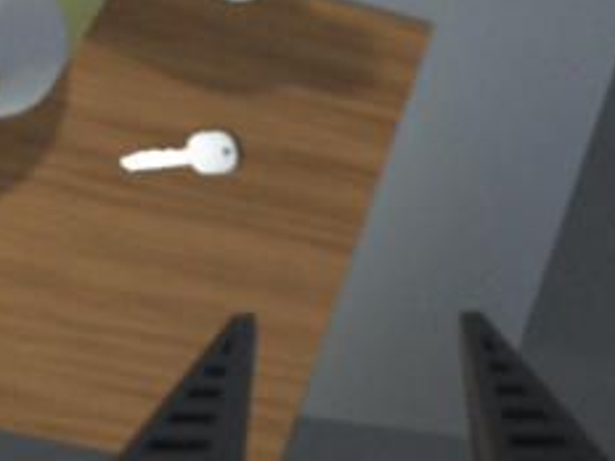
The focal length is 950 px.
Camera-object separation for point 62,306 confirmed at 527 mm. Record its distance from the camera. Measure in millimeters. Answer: 527
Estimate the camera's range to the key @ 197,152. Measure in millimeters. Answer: 464
